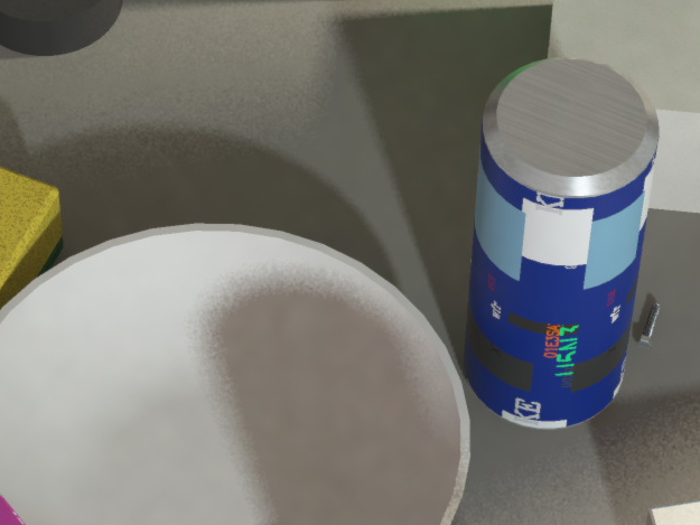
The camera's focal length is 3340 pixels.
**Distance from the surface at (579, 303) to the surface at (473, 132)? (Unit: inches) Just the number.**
5.8

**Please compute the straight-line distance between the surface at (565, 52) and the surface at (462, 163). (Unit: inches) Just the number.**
2.5

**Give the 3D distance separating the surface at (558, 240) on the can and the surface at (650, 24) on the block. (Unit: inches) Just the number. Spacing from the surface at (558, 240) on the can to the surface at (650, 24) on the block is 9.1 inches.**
9.1

